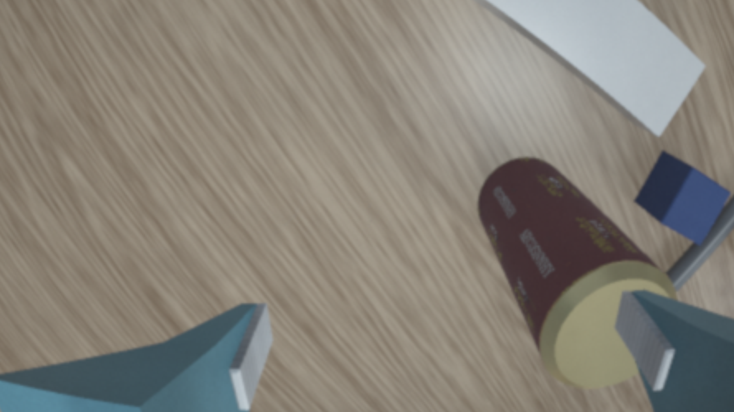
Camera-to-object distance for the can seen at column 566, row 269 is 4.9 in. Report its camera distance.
4.9 in.

